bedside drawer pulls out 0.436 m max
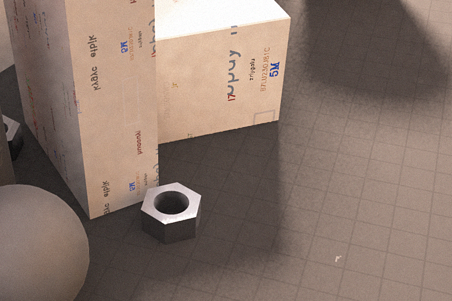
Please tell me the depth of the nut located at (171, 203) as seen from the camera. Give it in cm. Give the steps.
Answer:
Actual span ≈ 2.7 cm
Edges: (141, 213), (200, 213)
Span in the image = 200 - 141 = 59 px
Focal length ≈ 700 px
Distance from the camera = focal length × actual span / span in the image = 700 × 2.7 / 59 = 32.0 cm
